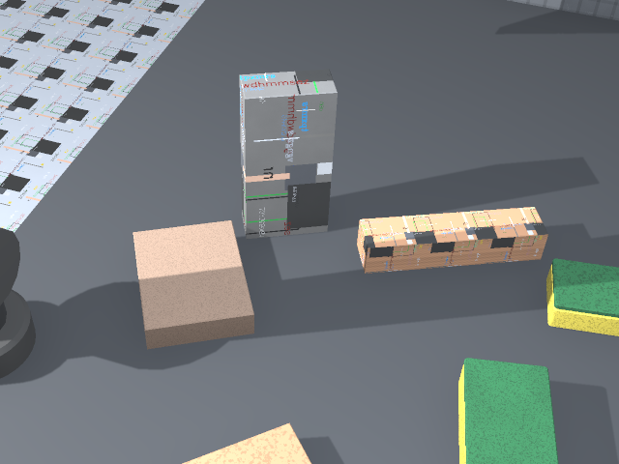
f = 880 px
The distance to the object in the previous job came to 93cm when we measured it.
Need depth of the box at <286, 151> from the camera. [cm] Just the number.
83.5
